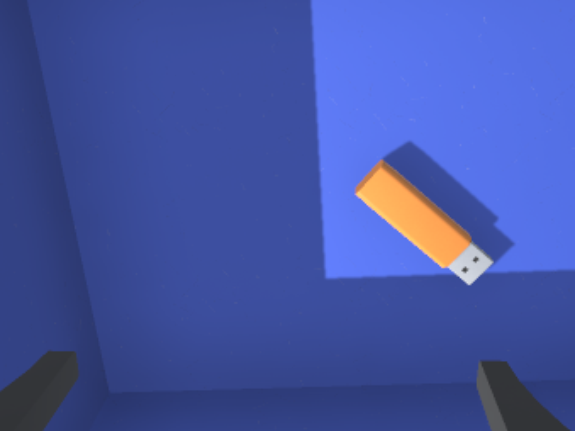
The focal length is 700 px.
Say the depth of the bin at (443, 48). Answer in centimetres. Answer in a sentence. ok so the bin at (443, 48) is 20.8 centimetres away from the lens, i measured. It's 20.8 centimetres away.
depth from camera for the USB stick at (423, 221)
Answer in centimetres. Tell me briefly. 21.7 centimetres.
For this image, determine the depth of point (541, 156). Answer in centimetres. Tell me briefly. 21.6 centimetres.
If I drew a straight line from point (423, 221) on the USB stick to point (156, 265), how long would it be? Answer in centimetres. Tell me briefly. Straight line: 9 centimetres.
